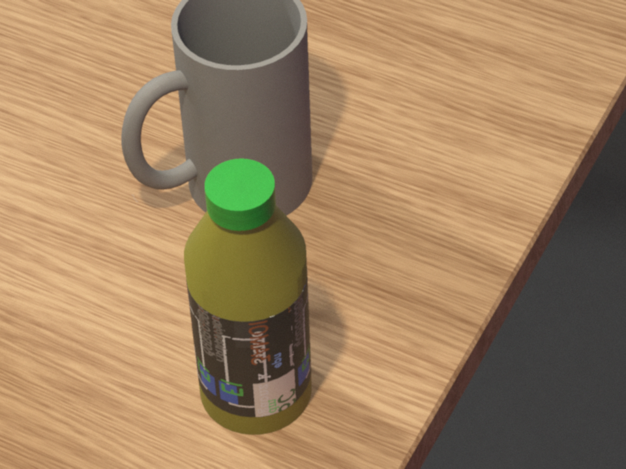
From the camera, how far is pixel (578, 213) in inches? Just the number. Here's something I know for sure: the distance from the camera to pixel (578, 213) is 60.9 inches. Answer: 60.9
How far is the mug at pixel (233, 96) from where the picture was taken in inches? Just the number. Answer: 25.3
